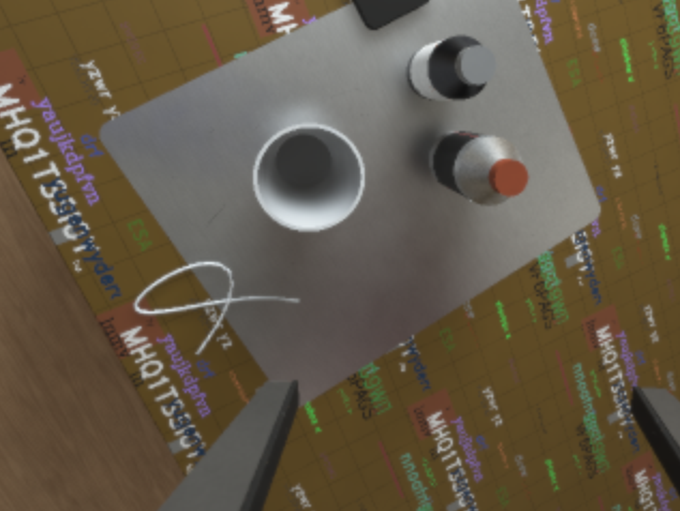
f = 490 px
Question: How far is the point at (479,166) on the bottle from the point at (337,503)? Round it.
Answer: 42 cm

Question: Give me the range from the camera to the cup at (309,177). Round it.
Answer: 48 cm

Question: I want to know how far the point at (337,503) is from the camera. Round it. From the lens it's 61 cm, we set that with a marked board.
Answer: 61 cm

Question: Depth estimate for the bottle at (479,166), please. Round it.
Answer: 39 cm

